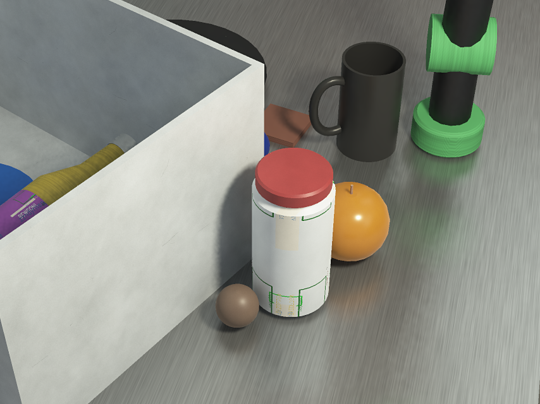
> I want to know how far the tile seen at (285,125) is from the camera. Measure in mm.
1124mm.
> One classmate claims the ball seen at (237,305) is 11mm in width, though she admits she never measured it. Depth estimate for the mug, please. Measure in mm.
1035mm.
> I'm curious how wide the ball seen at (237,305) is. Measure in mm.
39mm.
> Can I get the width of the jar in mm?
69mm.
